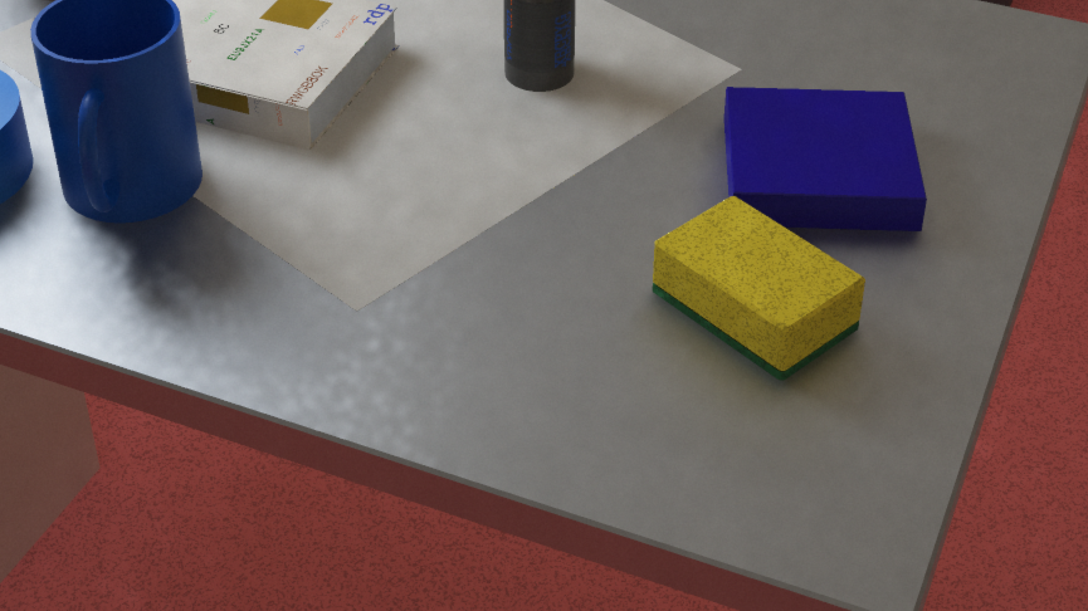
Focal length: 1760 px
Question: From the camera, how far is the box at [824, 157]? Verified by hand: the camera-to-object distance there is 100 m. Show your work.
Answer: 100 m can't be right, so I'll go by the picture.
Real size: about 11.5 cm
Edge pixels: (726, 156), (918, 161)
Apparent size = sqrt((918 - 726)^2 + (161 - 156)^2) = 192 px
Depth = focal length * real size / apparent size = 1760 * 11.5 / 192 = 105.4 cm
